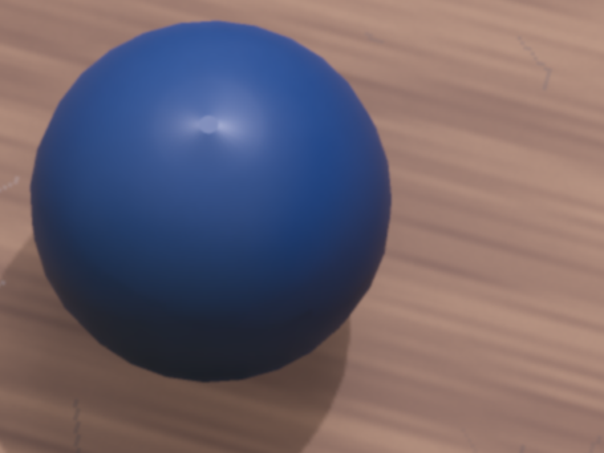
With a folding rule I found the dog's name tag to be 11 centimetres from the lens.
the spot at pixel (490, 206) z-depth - 62.4 centimetres.
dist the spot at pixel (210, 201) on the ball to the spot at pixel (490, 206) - 7.5 centimetres.
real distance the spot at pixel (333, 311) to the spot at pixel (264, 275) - 1.7 centimetres.
